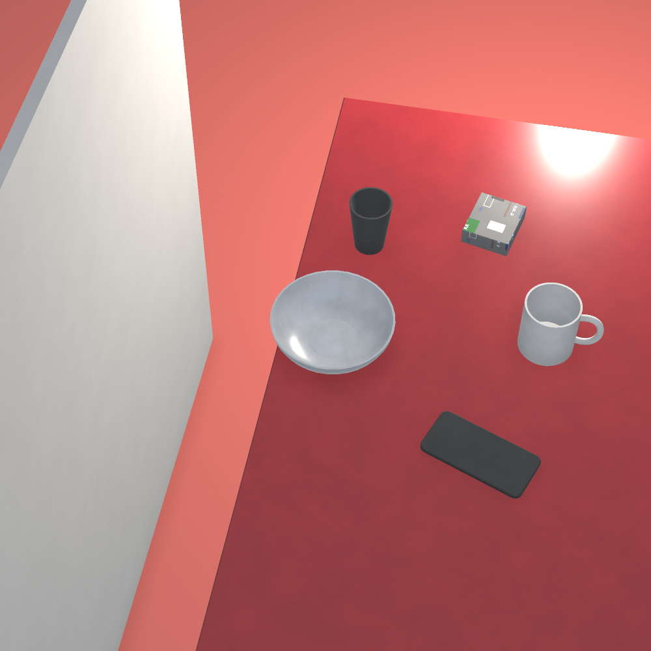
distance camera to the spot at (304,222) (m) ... 3.21
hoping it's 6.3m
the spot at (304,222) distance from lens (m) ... 3.21
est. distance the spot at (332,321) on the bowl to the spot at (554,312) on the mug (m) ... 0.33
